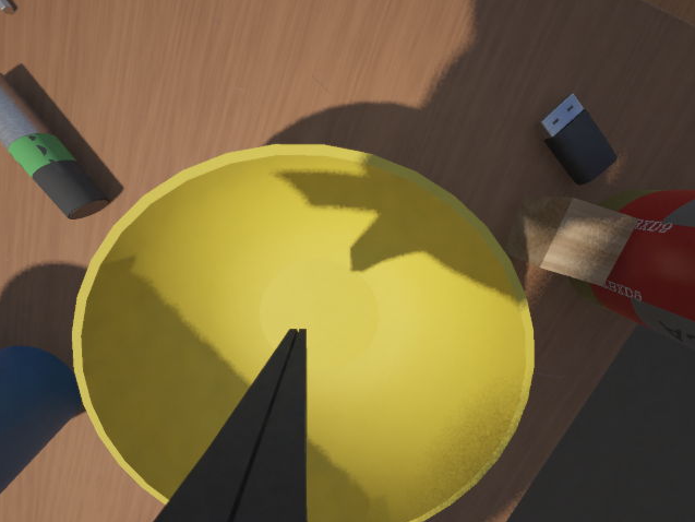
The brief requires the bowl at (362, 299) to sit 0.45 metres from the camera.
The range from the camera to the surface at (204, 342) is 0.15 metres.
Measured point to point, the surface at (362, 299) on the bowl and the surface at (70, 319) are 0.166 metres apart.
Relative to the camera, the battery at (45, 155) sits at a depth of 0.126 metres.
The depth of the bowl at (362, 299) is 0.159 metres.
